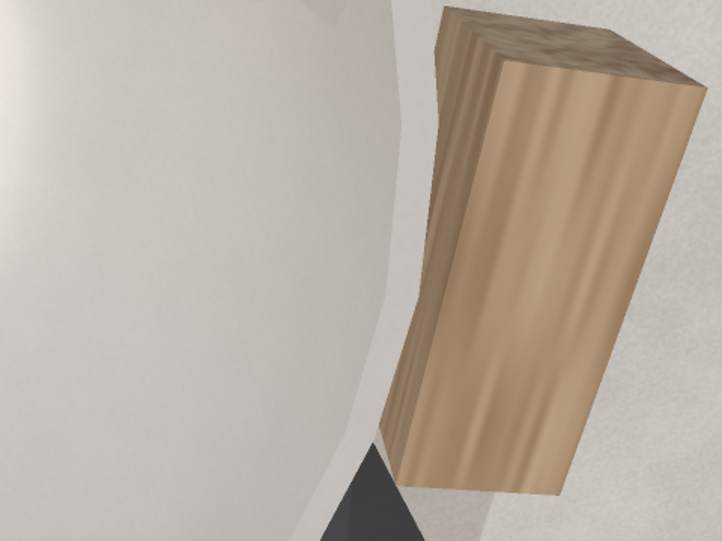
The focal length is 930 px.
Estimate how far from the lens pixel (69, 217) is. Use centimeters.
11.6
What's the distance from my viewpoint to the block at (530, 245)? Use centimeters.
10.8
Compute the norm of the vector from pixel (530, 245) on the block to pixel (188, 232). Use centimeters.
4
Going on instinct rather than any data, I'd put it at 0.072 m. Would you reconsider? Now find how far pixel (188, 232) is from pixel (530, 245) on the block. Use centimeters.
4
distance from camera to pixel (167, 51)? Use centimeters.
10.1
